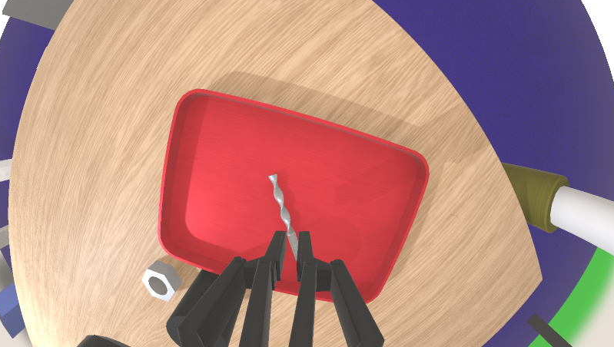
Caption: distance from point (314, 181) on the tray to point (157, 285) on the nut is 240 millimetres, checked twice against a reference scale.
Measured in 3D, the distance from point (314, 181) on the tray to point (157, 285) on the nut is 240 millimetres.
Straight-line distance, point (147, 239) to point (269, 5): 300 millimetres.
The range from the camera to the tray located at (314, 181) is 220 millimetres.
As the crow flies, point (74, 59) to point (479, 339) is 851 millimetres.
